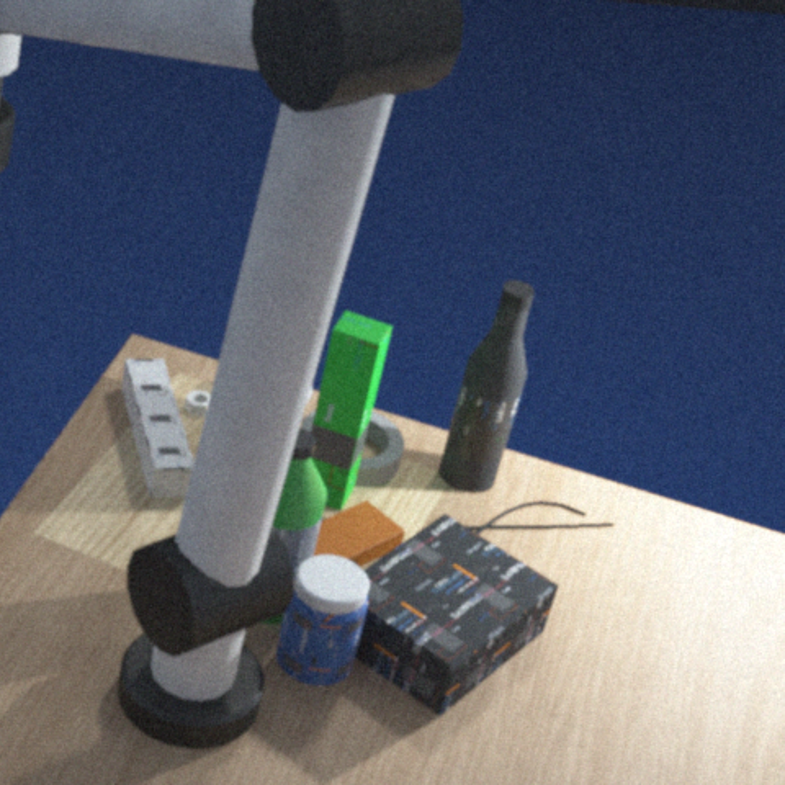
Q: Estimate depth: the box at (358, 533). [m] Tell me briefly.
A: Depth: 1.78 m.
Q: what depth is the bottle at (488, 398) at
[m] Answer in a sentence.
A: I'd estimate 1.83 m.
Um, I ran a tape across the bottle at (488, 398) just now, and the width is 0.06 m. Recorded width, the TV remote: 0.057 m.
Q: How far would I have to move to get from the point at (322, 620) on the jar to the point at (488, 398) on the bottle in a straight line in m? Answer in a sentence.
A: It comes to 0.38 m.
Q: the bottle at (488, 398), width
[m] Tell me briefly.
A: 0.06 m, going by the figure you gave.
